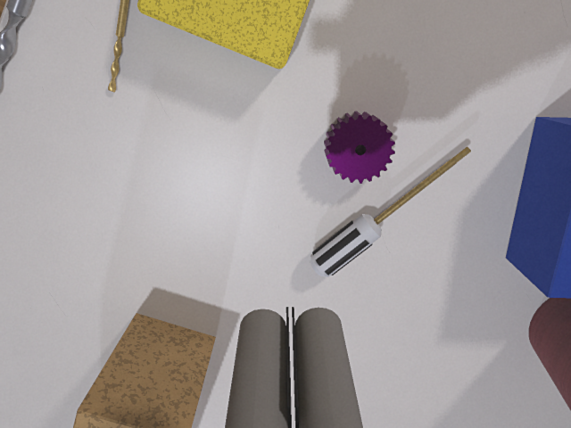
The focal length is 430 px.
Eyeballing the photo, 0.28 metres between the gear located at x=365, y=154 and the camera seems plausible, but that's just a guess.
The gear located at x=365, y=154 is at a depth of 0.233 metres.
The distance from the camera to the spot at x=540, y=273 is 0.233 metres.
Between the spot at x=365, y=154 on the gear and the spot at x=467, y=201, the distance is 0.075 metres.
